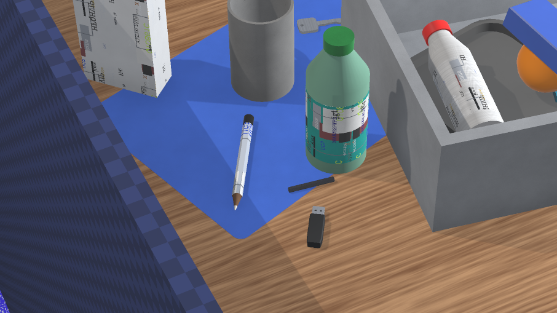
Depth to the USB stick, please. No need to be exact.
126 centimeters
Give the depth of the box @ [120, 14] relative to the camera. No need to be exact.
135 centimeters
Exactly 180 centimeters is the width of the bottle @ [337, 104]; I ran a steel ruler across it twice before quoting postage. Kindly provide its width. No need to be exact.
That 180 centimeters doesn't fit this picture. I'd estimate 6 centimeters.
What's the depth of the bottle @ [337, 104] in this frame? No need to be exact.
125 centimeters
